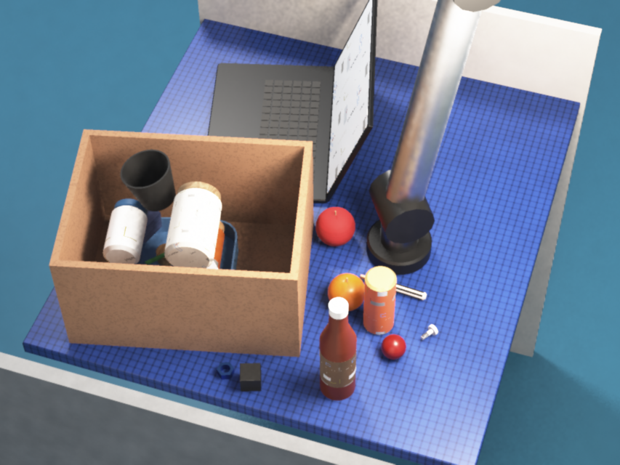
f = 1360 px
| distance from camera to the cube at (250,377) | 2.27 meters |
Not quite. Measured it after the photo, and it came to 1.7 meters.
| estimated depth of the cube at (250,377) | 1.7 meters |
